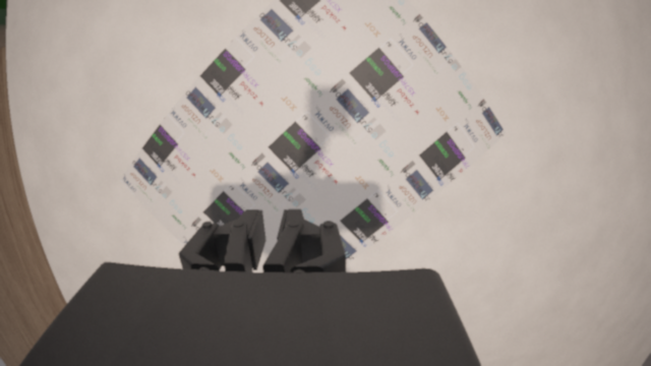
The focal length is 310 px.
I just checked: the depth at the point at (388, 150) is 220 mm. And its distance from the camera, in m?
Seen from the camera, the point at (388, 150) lies at a depth of 0.22 m.

